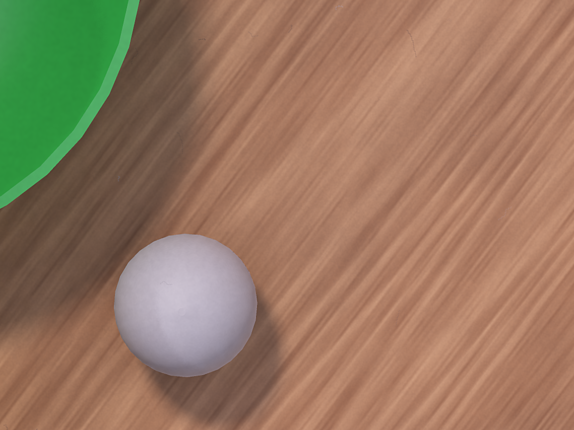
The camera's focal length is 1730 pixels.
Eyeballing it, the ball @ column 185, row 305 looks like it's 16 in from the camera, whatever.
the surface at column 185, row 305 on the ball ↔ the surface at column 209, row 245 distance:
0.9 in
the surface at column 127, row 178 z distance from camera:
21.2 in
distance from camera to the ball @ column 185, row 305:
19.6 in
